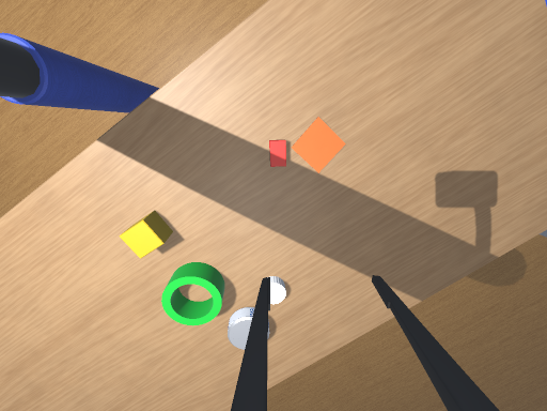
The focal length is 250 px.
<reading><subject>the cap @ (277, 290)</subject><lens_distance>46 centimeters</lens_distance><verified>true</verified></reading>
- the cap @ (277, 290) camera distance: 46 centimeters
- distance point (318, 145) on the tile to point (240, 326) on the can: 35.5 centimeters
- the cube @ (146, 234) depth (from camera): 38.3 centimeters
